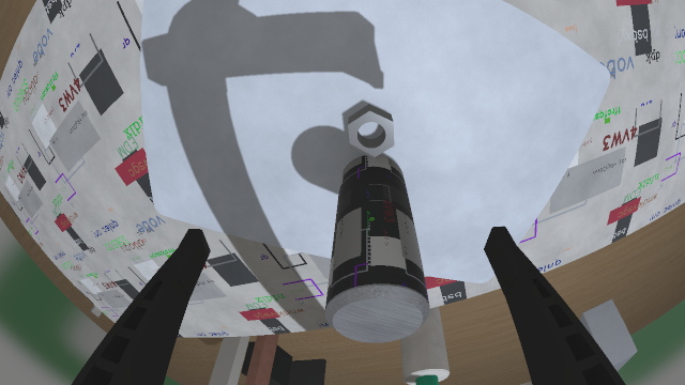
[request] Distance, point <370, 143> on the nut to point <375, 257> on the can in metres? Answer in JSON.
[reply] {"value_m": 0.104}
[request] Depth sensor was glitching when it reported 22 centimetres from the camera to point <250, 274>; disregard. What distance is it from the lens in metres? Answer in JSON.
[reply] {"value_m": 0.33}
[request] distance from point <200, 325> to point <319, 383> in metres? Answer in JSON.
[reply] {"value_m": 2.189}
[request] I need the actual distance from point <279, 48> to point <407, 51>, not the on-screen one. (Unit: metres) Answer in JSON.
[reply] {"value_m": 0.09}
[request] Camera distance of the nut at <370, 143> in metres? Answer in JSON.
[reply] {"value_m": 0.216}
